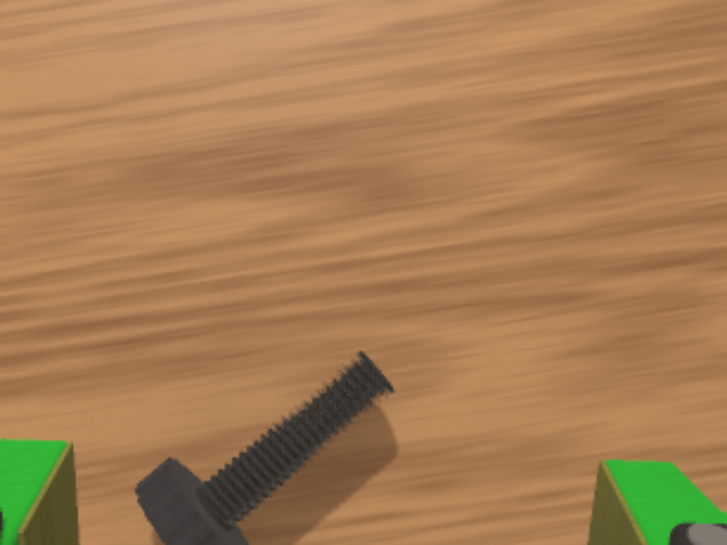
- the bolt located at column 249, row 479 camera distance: 19.5 cm
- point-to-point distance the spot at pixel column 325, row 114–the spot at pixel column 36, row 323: 8.2 cm
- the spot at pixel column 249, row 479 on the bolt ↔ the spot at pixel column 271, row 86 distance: 9.1 cm
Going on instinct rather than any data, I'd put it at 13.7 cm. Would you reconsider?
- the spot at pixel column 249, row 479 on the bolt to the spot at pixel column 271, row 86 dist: 9.1 cm
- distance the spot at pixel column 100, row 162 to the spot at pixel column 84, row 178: 0.5 cm
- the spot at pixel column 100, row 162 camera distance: 22 cm
